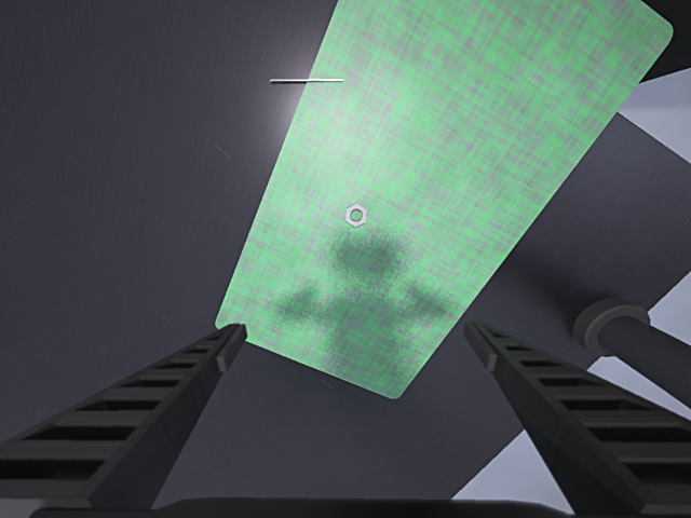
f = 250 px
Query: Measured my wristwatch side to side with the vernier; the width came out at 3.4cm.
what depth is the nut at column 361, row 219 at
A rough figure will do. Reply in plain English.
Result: 31cm, roughly.
